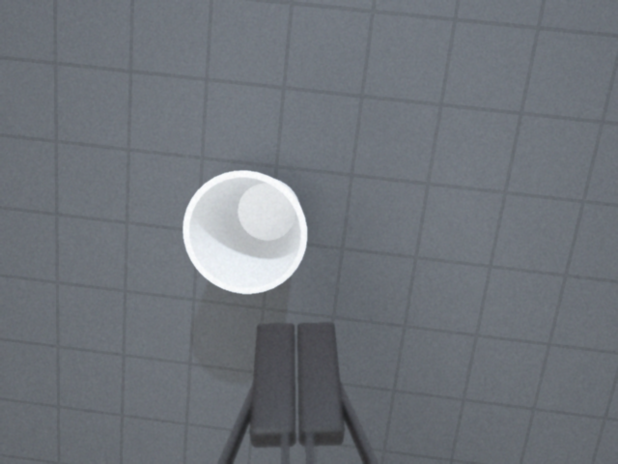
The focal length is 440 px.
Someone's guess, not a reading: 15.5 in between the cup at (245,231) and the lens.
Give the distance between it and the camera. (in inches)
About 12.5 in
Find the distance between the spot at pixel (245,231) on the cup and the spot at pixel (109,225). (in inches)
About 4.1 in
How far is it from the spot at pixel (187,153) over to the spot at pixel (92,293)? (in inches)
About 5.3 in
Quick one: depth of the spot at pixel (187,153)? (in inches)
About 12.4 in
